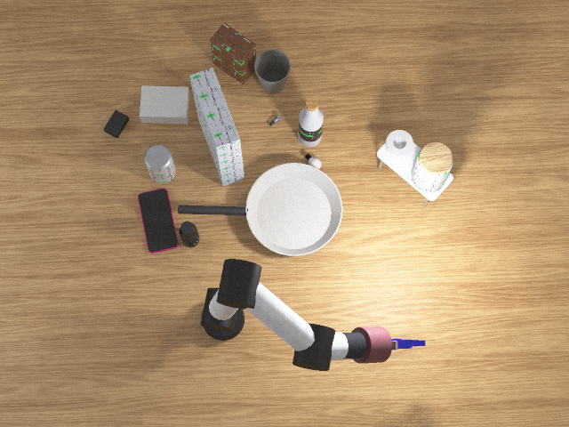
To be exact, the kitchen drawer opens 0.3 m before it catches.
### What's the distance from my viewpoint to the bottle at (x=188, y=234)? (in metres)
About 2.7 m

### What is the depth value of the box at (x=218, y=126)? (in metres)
About 2.6 m

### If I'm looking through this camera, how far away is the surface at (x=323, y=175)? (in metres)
About 2.8 m

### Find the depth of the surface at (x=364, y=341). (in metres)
About 2.5 m

